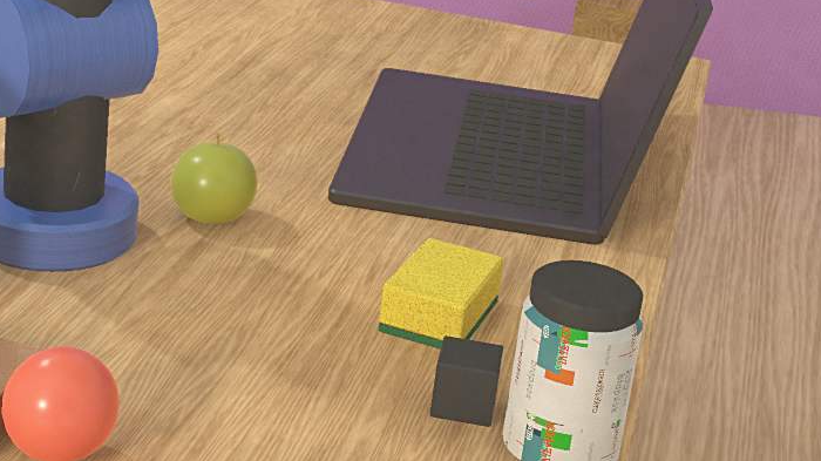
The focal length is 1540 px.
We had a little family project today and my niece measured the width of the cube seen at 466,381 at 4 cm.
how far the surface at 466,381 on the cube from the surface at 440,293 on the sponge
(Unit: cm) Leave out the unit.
11

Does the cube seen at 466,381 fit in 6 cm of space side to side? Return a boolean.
True

